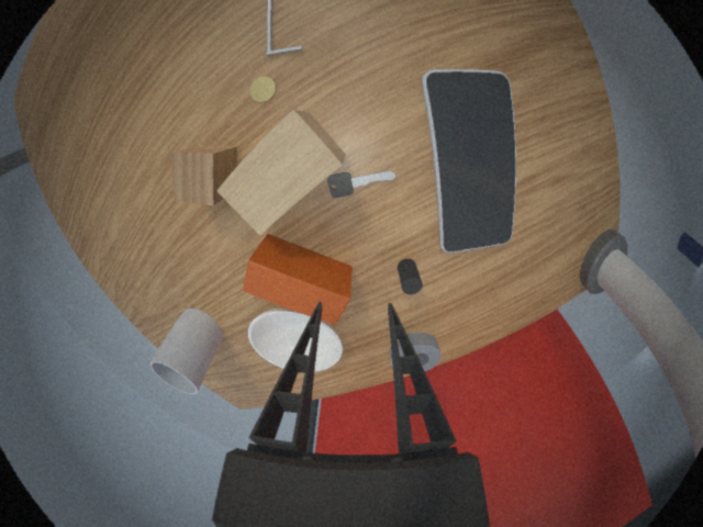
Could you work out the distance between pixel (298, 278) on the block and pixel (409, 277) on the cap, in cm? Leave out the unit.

8.7

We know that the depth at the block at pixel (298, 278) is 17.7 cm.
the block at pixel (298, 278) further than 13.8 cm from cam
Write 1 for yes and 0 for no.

1

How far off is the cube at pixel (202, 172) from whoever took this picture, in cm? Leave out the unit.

14.1

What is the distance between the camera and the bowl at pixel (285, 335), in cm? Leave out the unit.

27.4

